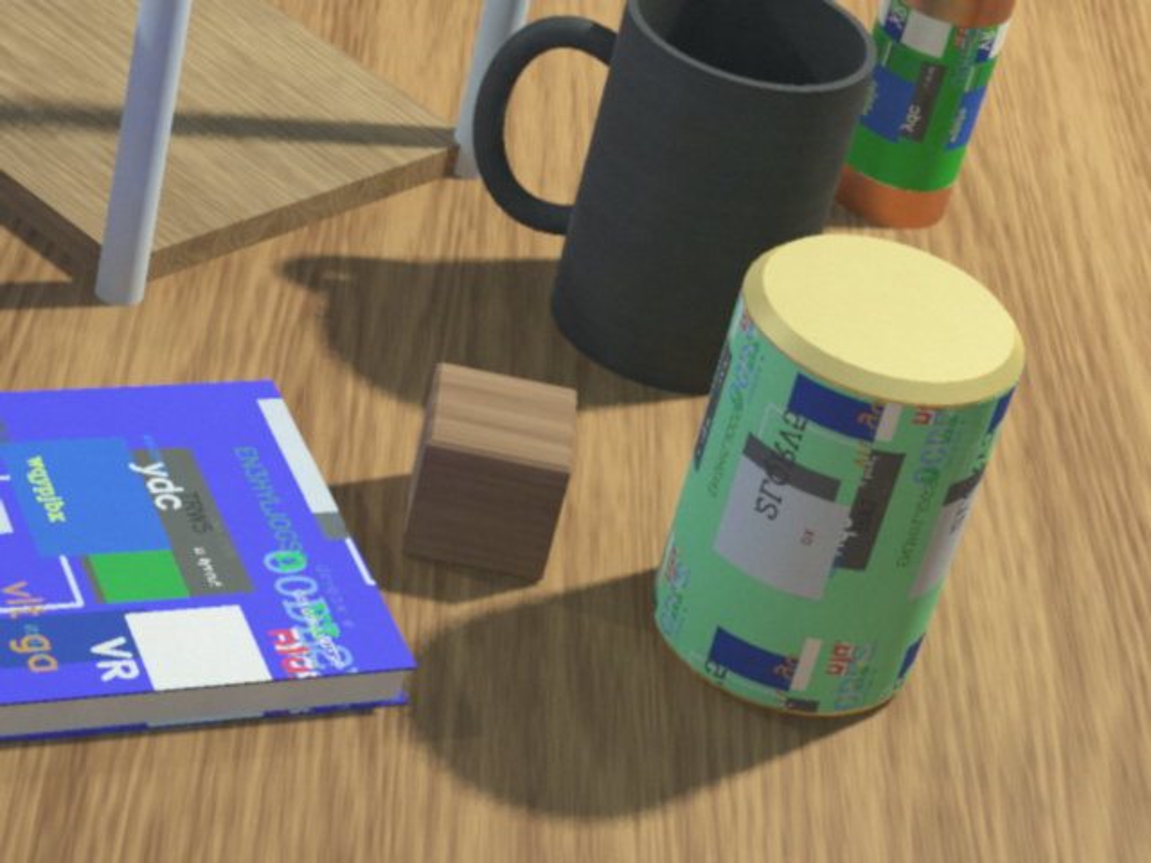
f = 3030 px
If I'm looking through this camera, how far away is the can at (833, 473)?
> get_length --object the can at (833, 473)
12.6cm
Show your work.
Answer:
True size ≈ 12.6 cm (from the question)
Endpoints: (756, 705), (908, 247)
Size in the image = √((908 − 756)² + (705 − 247)²) = 483 px
Distance from the camera = focal length × true size / size in the image = 3030 × 12.6 / 483 = 79.0 cm
